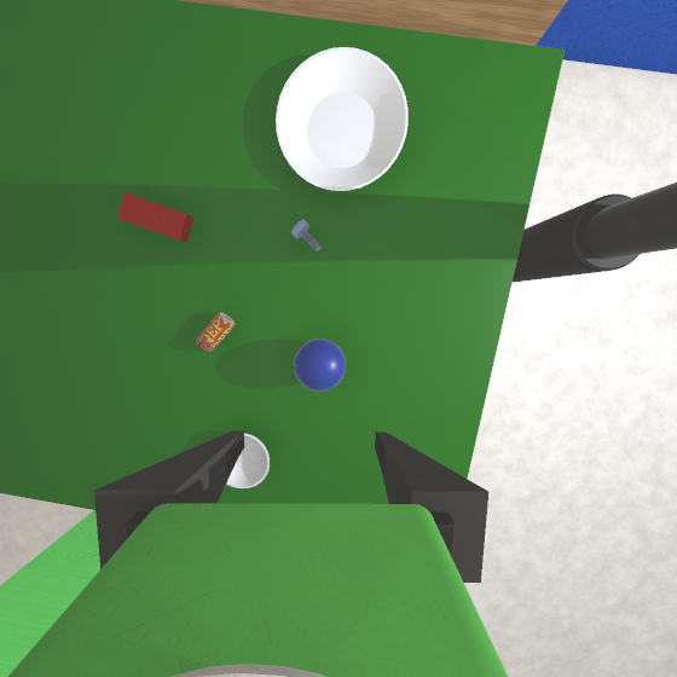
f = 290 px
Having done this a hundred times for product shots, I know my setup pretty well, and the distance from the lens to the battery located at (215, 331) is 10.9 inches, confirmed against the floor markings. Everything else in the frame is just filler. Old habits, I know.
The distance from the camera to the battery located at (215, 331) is 10.9 inches.
